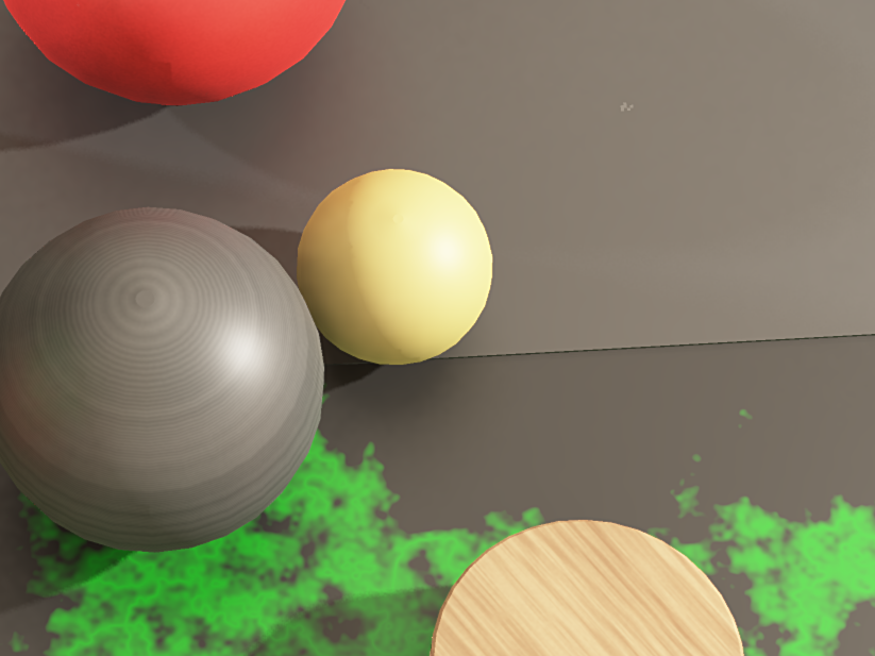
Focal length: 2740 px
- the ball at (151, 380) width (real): 0.065 metres
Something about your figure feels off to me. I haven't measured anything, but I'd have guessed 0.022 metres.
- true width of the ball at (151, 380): 0.065 metres
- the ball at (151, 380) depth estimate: 0.498 metres
